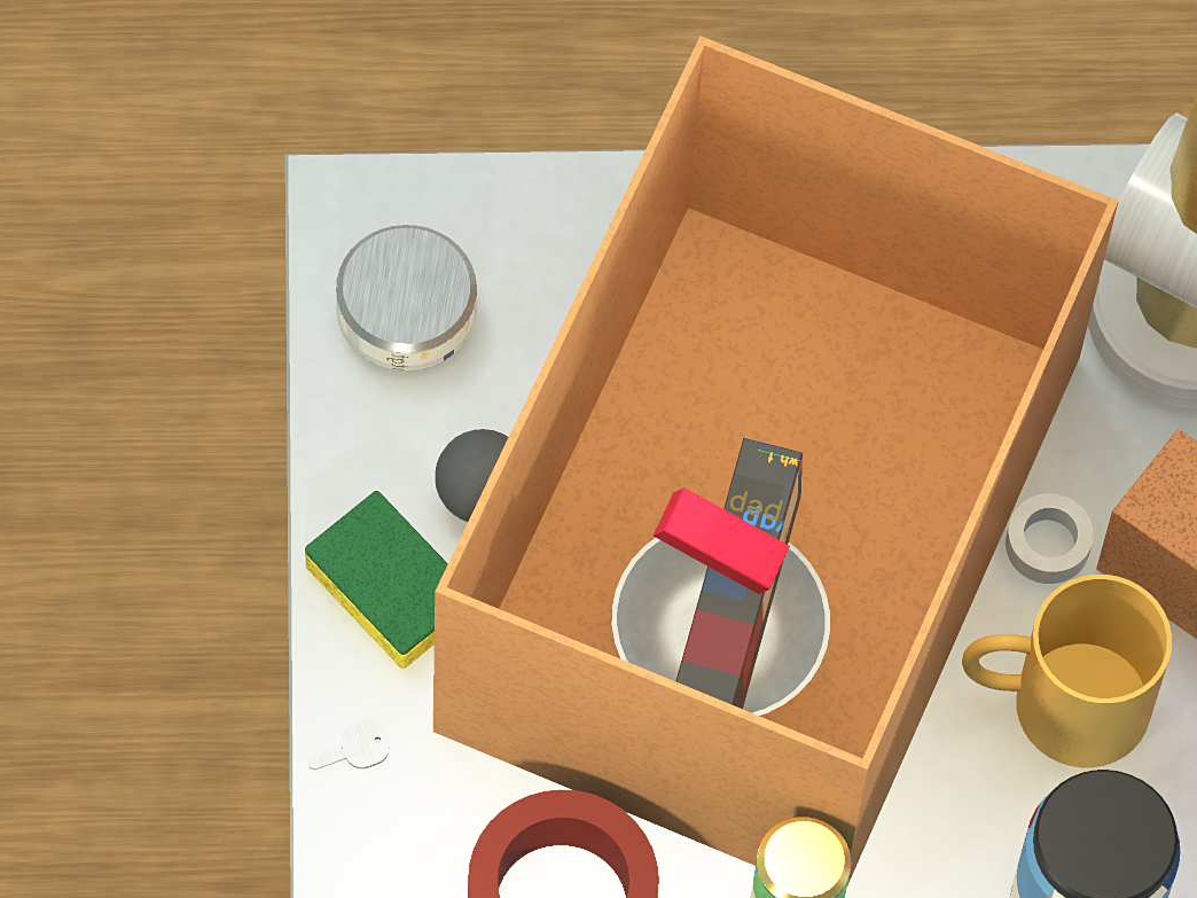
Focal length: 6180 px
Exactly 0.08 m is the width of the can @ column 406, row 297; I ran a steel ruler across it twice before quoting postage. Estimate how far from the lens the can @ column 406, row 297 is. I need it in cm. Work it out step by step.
Actual size ≈ 8.0 cm (from the question)
Edges: (336, 298), (476, 298)
Size in pixels = 476 − 336 = 140 px
Depth = focal length × actual size / size in pixels = 6180 × 8.0 / 140 = 353.1 cm
